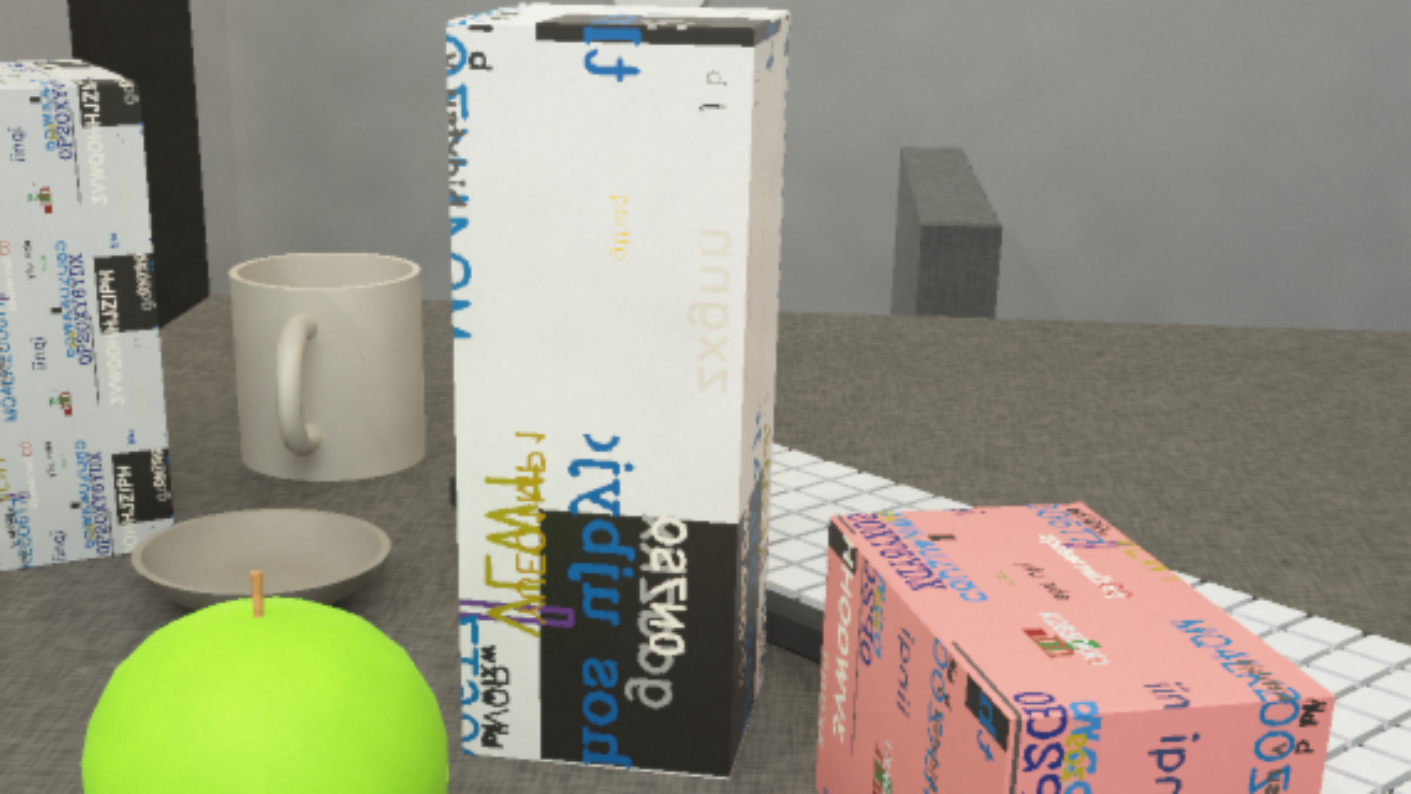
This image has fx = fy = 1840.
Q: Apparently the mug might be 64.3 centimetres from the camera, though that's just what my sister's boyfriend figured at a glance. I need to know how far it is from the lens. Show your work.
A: Actual size ~ 7.5 cm
Edges: (236, 369), (422, 364)
Apparent size = sqrt((422 - 236)**2 + (369 - 364)**2) = 186 px
Distance from the camera = focal length * actual size / apparent size = 1840 * 7.5 / 186 = 74.2 cm
